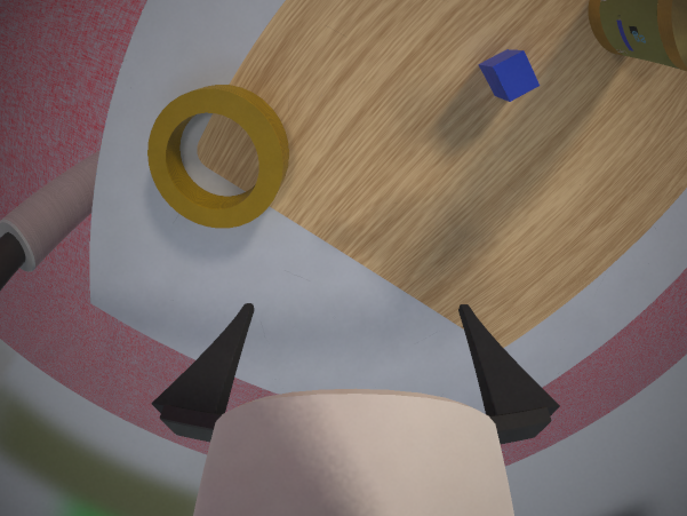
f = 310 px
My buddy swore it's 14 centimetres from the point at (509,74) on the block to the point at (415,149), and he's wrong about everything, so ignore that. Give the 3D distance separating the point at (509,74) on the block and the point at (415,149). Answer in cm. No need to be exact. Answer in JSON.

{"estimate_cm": 9}

